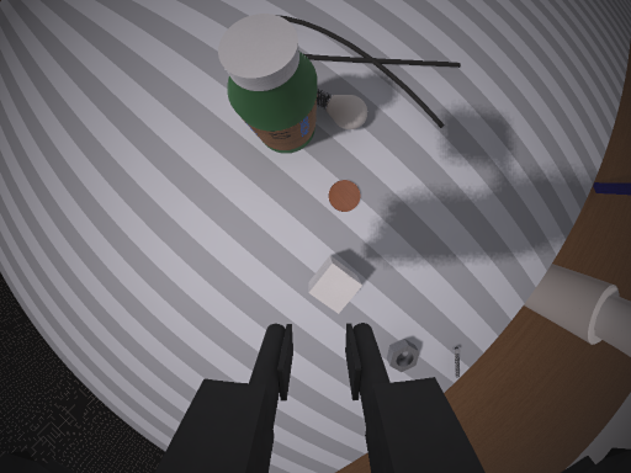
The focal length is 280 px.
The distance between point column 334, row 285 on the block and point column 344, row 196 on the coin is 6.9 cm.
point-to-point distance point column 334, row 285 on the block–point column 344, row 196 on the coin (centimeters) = 6.9
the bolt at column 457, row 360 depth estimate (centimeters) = 23.2
